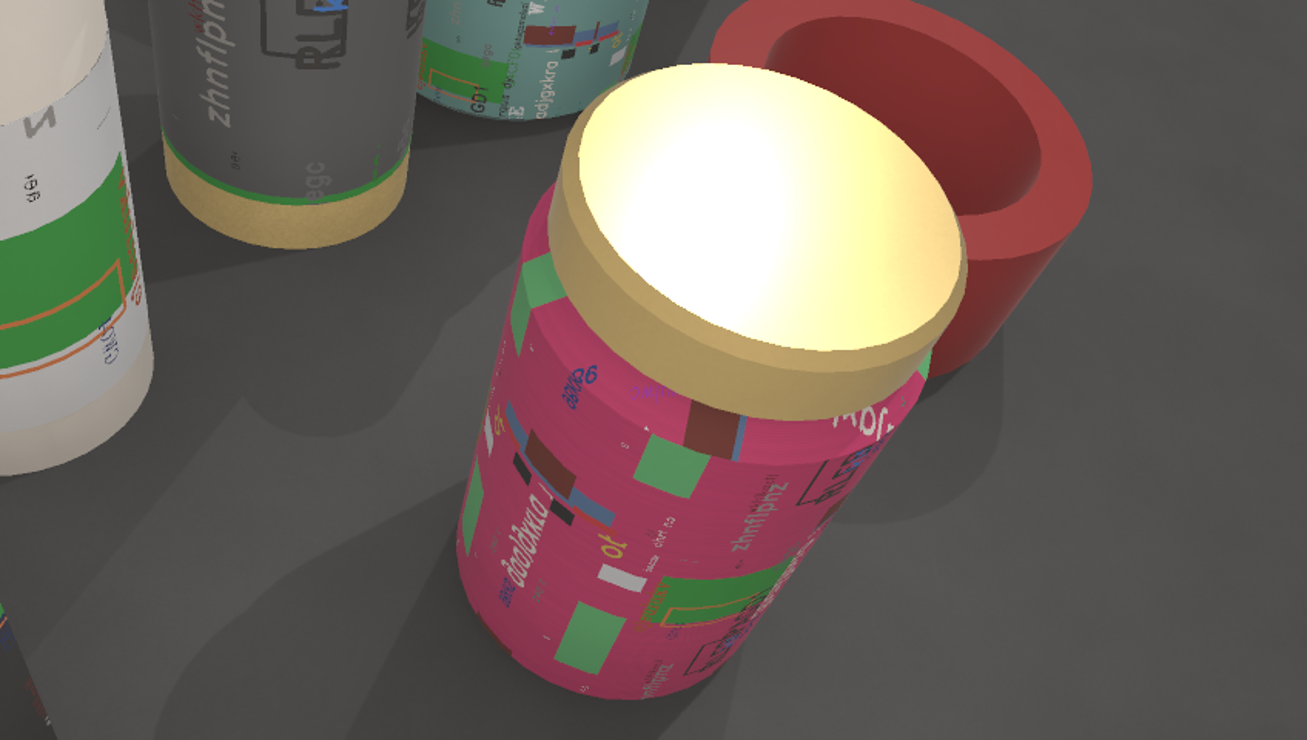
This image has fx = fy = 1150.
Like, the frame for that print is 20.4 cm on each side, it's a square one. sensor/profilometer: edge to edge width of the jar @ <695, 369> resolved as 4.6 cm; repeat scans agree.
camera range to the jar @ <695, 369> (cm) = 11.5
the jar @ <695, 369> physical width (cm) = 4.6
